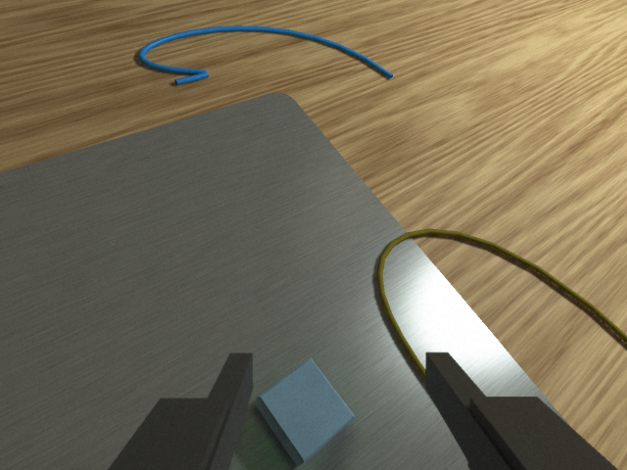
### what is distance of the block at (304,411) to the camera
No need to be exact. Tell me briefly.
Measured from the camera, the block at (304,411) is 19 cm away.

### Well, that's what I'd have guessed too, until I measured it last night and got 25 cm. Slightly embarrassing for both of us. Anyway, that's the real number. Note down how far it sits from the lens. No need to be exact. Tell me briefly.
The block at (304,411) is at a depth of 25 cm.

